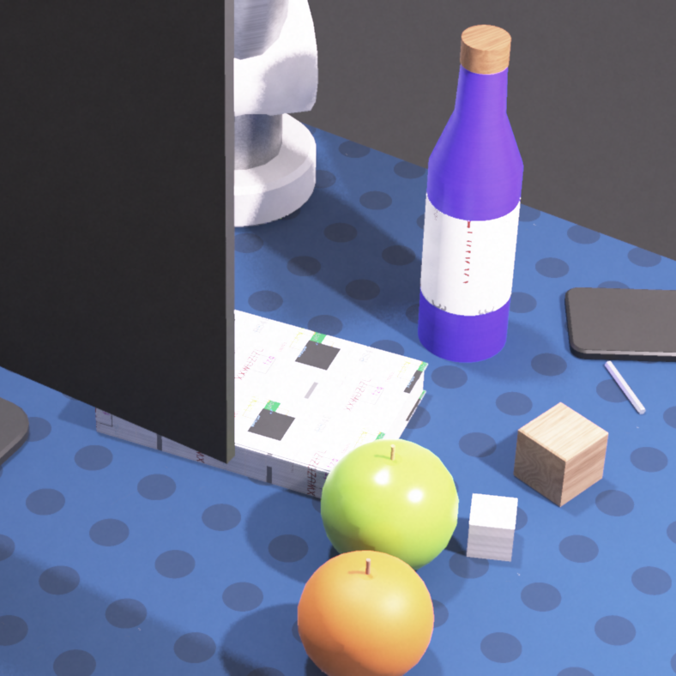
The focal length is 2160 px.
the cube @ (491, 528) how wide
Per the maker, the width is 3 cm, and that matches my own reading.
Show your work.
Real size: about 3.0 cm, as given
No estimate is needed, so the answer is 3.0 cm.
